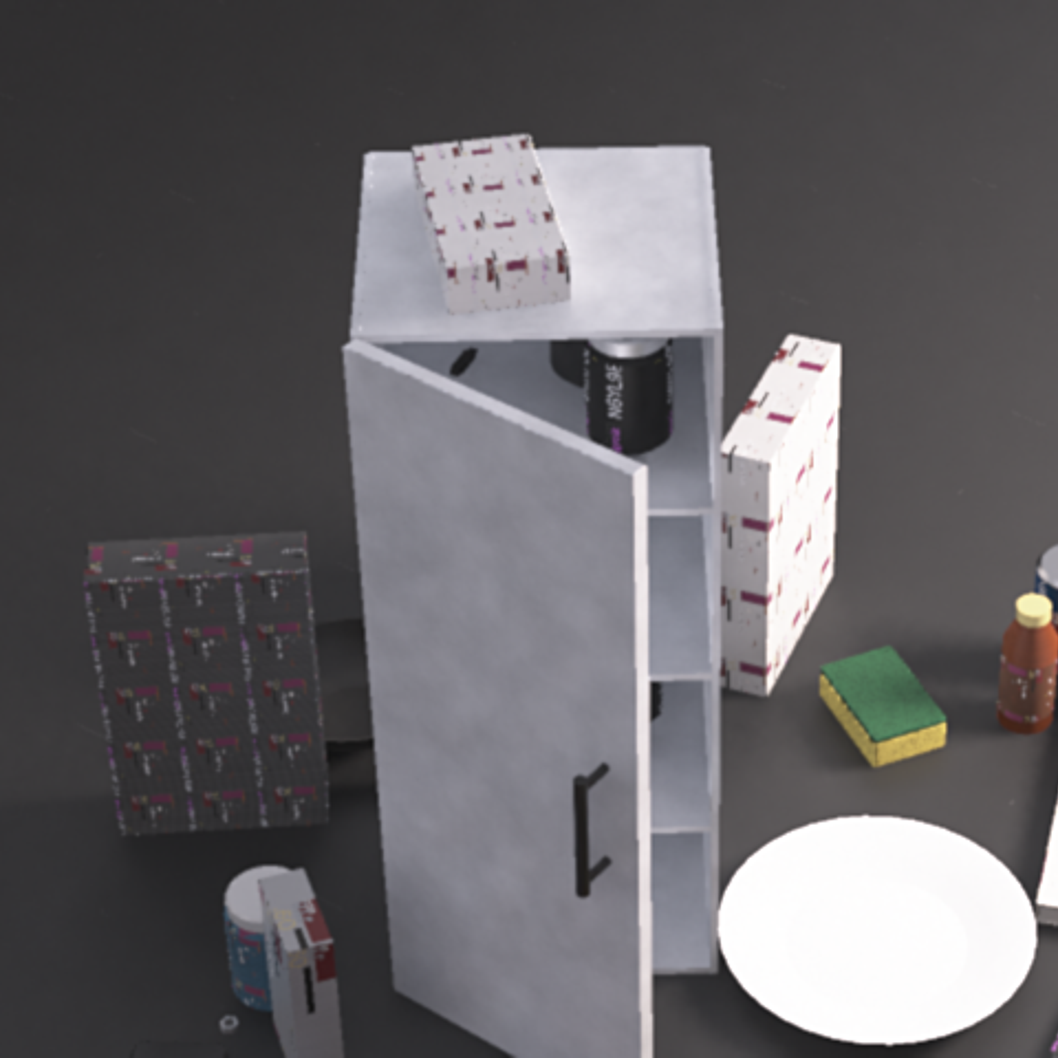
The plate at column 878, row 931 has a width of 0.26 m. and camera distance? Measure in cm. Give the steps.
Real size ≈ 26.0 cm (your figure)
Endpoints: (719, 930), (1034, 930)
Size in the image = 1034 - 719 = 315 px
Focal length ≈ 3260 px
Depth = focal length * real size / size in the image = 3260 * 26.0 / 315 = 269.1 cm
